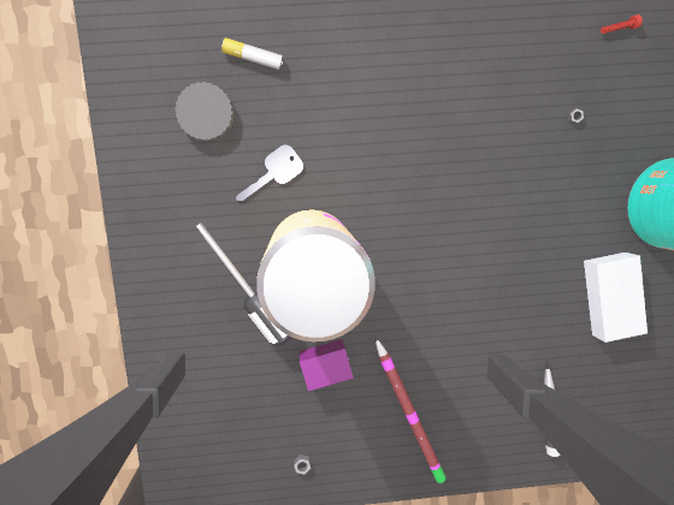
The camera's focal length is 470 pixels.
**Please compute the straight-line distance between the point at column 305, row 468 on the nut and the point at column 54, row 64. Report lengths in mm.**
919 mm

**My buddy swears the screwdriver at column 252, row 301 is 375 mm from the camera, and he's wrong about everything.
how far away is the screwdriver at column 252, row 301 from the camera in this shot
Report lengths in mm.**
358 mm

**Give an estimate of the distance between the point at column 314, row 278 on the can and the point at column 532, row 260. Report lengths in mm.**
222 mm

